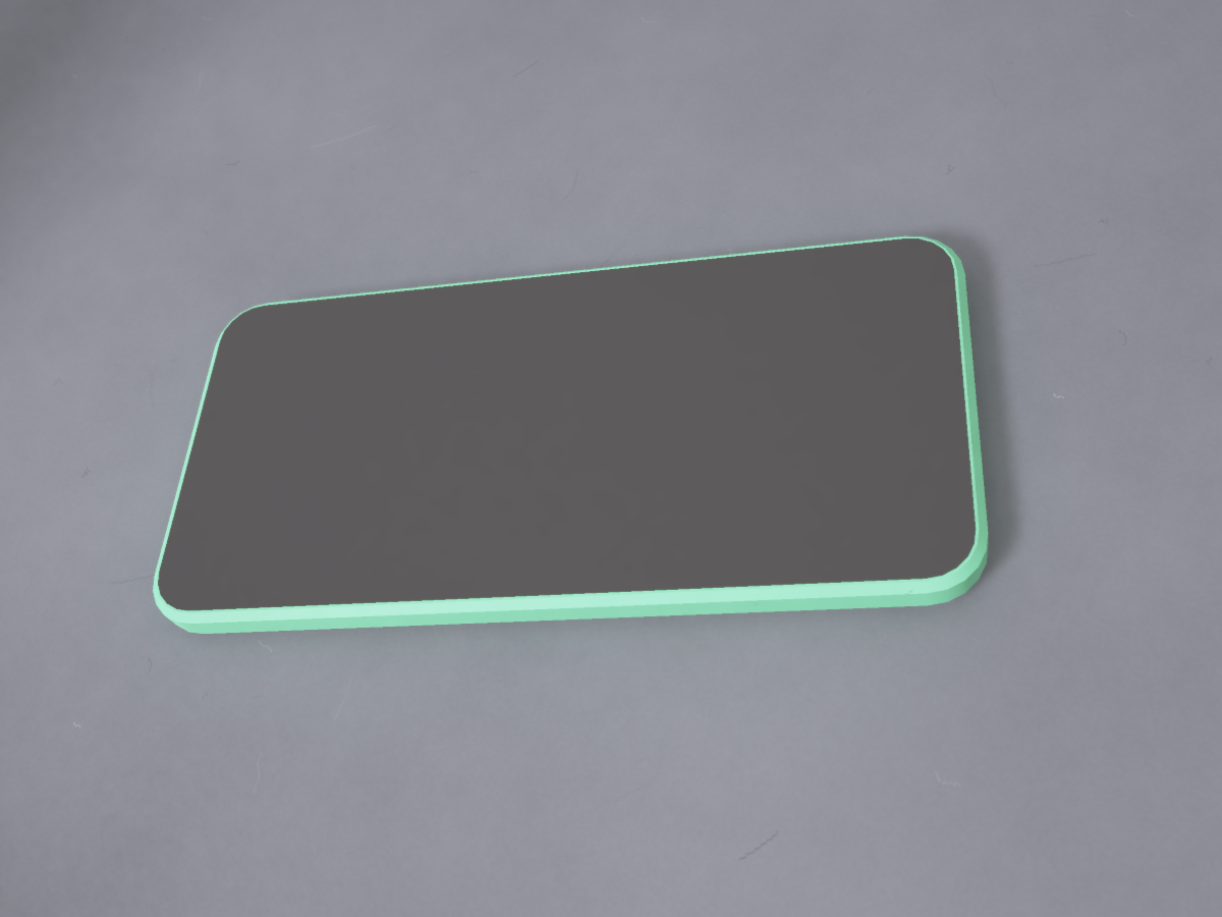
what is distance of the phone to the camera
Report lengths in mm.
252 millimetres.
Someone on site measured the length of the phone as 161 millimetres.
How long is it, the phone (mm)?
161 millimetres.
